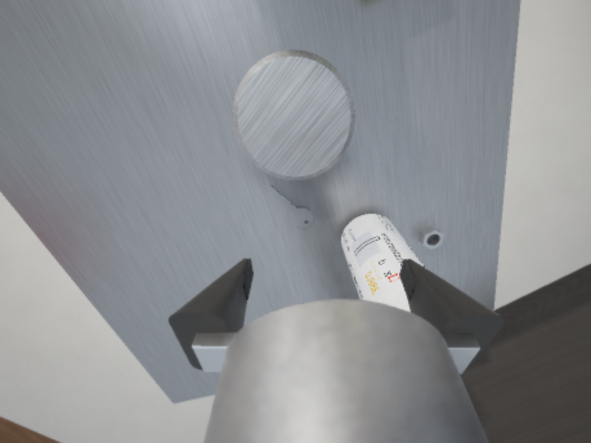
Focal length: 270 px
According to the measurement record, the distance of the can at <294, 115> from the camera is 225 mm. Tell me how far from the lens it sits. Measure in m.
0.225
